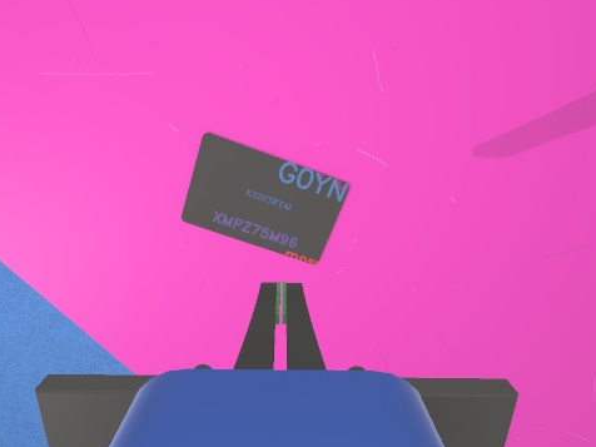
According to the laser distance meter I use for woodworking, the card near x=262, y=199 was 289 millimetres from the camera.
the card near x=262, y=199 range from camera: 289 millimetres
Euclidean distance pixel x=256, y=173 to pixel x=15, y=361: 1851 millimetres
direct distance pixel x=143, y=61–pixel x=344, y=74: 143 millimetres
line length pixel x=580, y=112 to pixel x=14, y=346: 1982 millimetres
